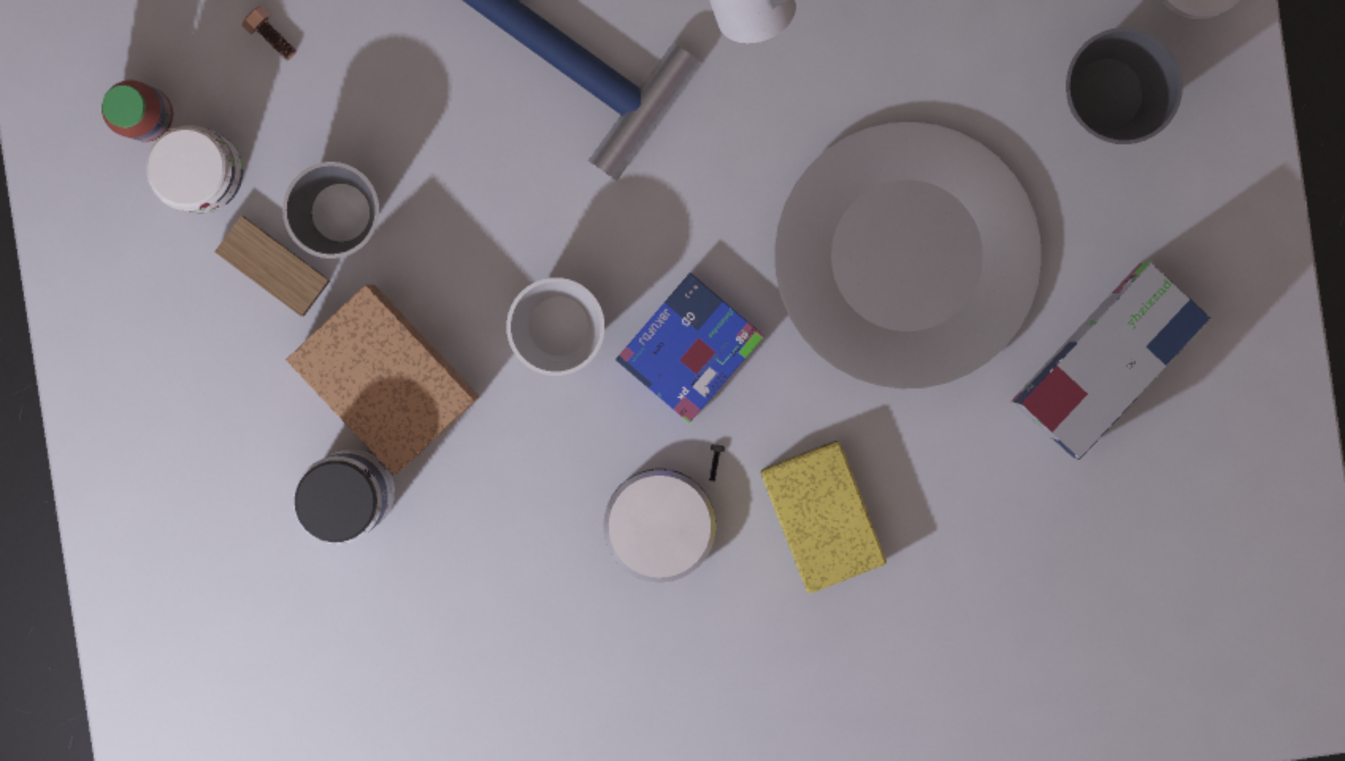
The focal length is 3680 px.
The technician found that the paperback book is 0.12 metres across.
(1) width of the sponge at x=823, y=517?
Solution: 0.06 metres
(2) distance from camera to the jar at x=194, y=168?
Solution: 2.7 metres
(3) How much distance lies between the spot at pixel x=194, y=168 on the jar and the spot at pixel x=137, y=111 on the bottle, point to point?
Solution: 0.06 metres
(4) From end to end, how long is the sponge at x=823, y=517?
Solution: 0.1 metres
